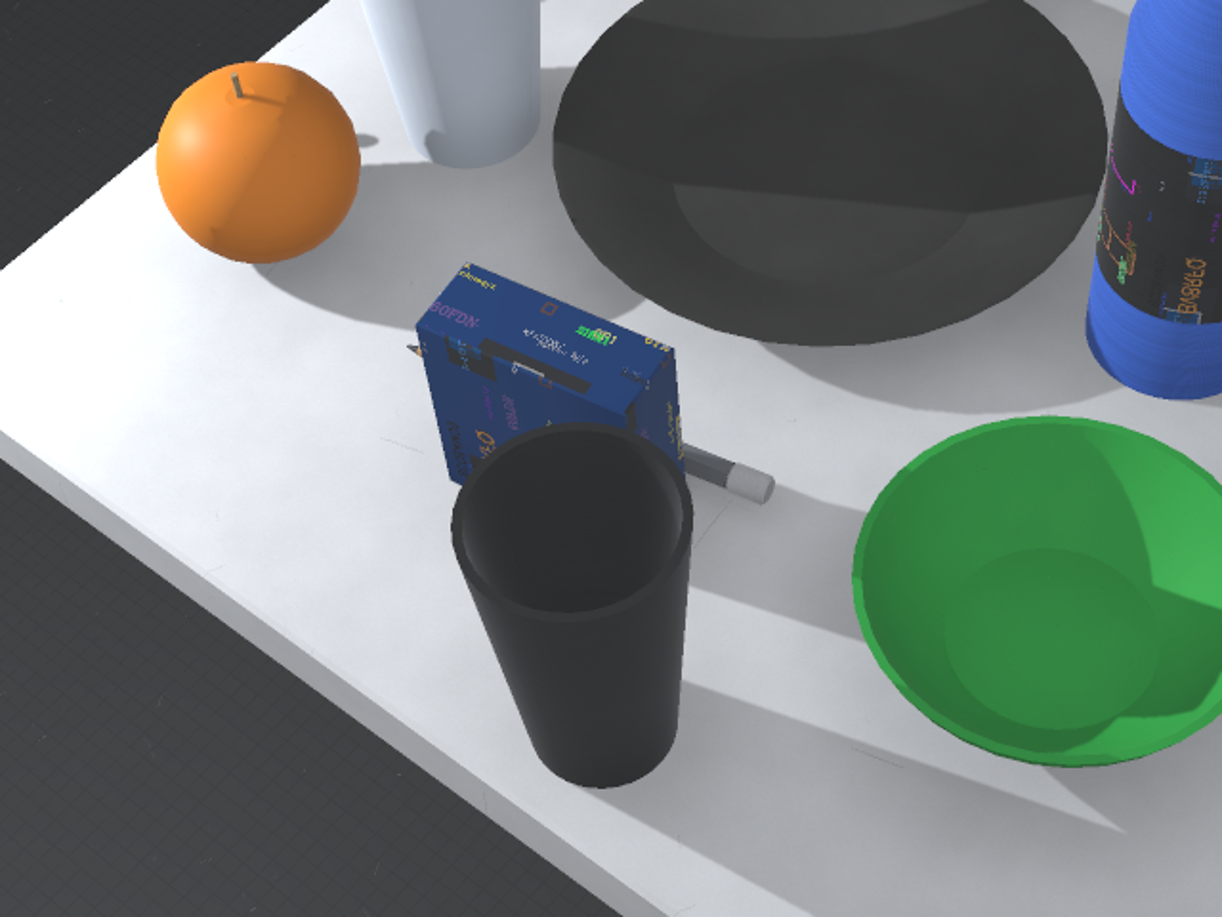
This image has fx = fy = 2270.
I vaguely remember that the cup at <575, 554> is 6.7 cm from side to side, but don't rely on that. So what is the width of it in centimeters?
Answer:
5.8
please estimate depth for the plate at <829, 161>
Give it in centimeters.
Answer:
82.9
